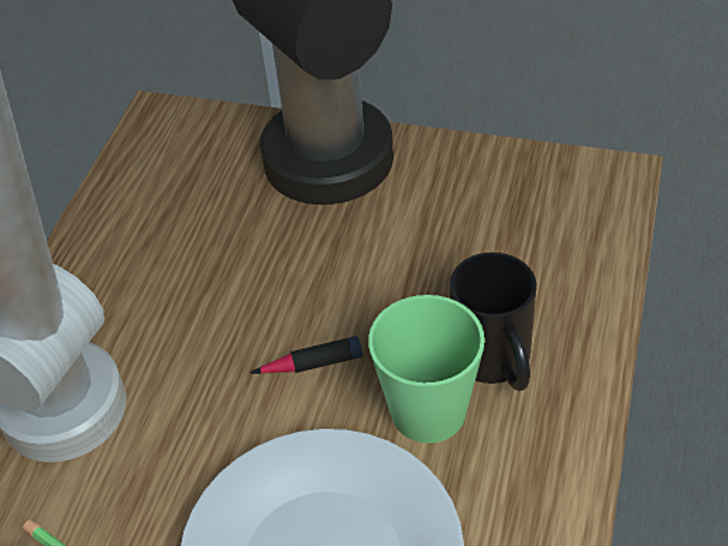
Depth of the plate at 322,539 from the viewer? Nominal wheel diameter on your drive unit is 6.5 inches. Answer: 31.5 inches from the camera.
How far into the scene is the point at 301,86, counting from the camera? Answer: Estimated at 38 inches.
